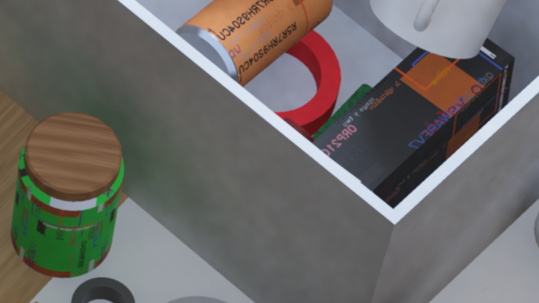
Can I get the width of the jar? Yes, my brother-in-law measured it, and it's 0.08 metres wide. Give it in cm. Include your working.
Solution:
Physical span = 8.0 cm (given)
There's nothing to calculate: the width is 8.0 cm.
